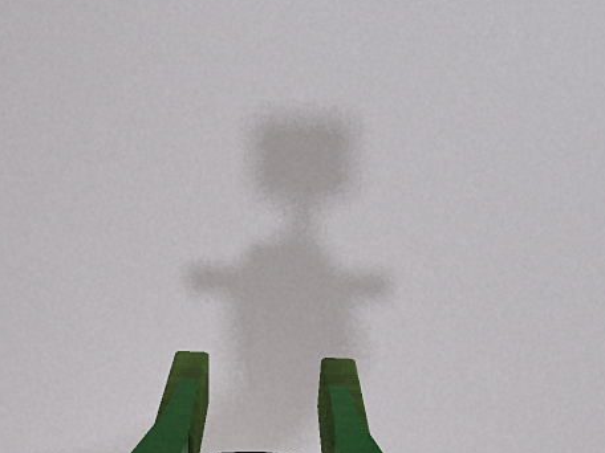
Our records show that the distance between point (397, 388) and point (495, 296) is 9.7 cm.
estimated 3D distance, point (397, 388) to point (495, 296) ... 9.7 cm
